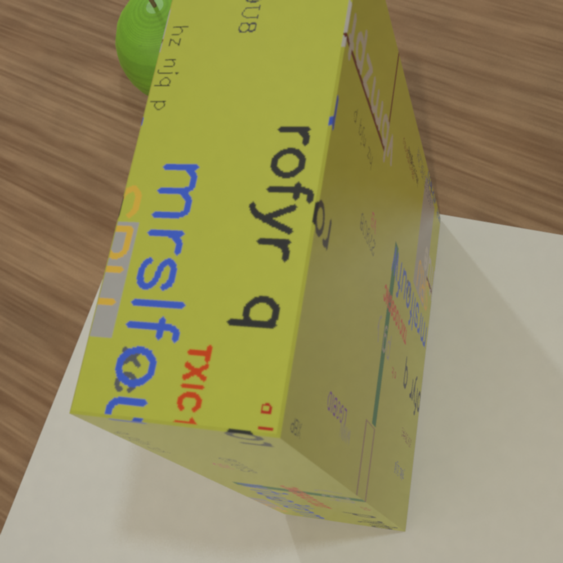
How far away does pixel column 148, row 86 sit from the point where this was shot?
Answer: 47.8 cm
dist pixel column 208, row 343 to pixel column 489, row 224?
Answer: 24.9 cm
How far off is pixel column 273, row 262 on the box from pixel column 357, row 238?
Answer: 5.4 cm
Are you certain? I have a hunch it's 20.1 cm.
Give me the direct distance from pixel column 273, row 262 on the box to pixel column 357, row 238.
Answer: 5.4 cm
